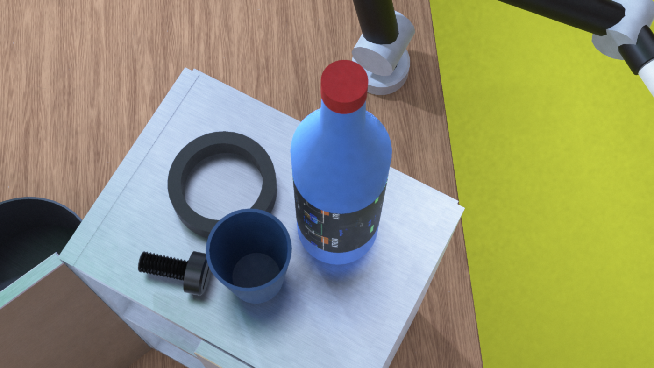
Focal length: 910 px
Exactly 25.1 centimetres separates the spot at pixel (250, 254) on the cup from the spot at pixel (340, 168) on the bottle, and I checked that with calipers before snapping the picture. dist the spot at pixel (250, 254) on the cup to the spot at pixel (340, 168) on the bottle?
25.1 centimetres.
